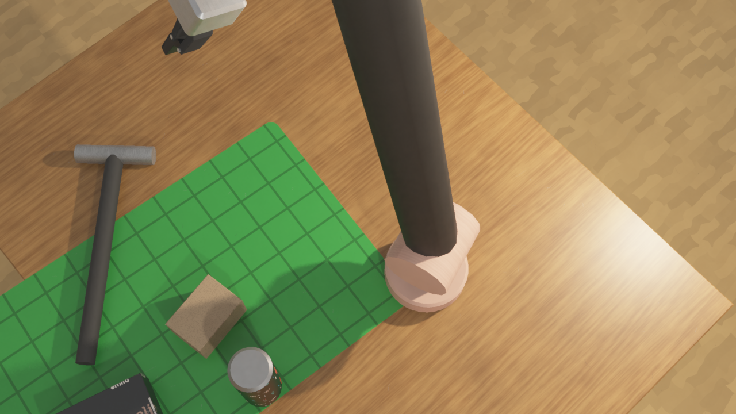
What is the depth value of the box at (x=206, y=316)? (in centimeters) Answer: 106.7
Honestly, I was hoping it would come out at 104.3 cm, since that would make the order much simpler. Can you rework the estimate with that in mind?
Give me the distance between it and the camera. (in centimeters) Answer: 106.7
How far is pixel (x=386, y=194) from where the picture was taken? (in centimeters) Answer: 118.9
